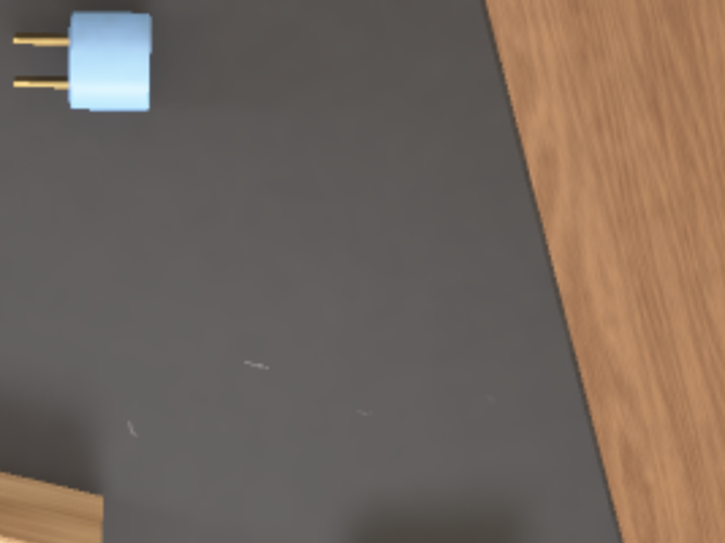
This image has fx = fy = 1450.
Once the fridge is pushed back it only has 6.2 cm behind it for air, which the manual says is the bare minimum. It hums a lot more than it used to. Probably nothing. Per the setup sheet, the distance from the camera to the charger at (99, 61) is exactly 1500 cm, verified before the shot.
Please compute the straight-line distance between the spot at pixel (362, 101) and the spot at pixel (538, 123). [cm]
101.8 cm
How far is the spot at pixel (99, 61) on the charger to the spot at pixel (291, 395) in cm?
13.7 cm
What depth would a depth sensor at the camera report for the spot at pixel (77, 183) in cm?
43.2 cm
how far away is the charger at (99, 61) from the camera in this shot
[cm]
1500 cm can't be right. It looks like about 39.2 cm.
